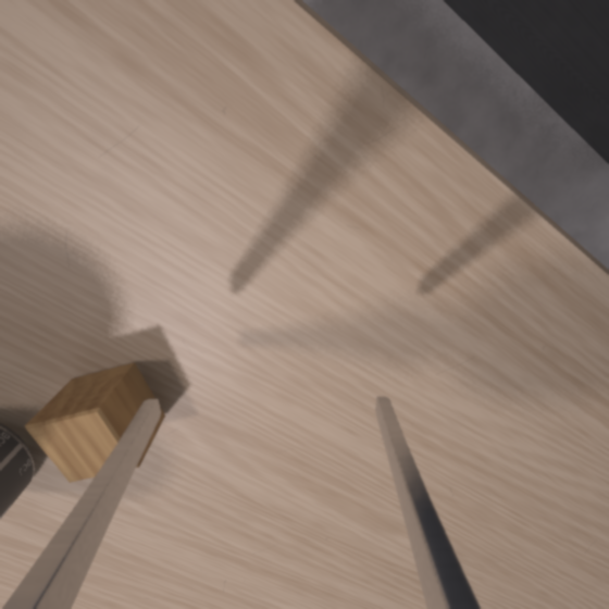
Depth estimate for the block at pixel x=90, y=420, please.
0.125 m
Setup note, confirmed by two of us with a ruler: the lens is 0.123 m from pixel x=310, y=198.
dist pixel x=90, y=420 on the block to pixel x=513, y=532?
0.222 m
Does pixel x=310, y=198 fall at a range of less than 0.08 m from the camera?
no
